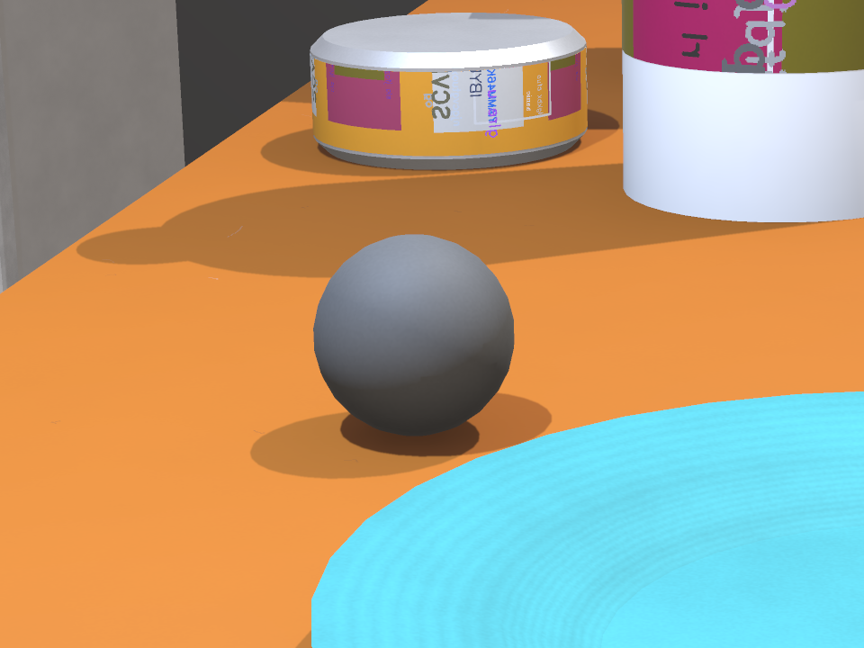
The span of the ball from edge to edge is 1.5 inches.
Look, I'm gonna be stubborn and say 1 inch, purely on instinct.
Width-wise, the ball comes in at 1.5 inches.
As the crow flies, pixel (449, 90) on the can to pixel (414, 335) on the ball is 10.3 inches.
